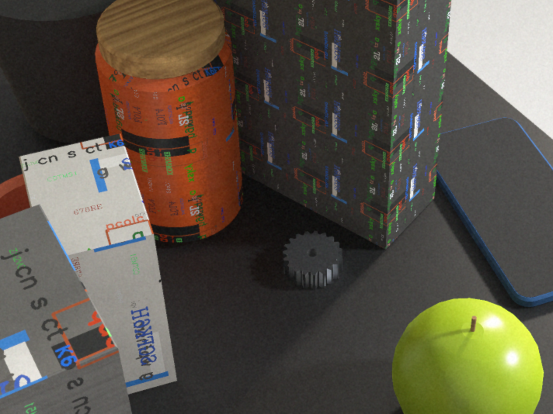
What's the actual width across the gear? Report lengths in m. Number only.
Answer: 0.04
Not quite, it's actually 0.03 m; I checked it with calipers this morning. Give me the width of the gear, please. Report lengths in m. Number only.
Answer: 0.03
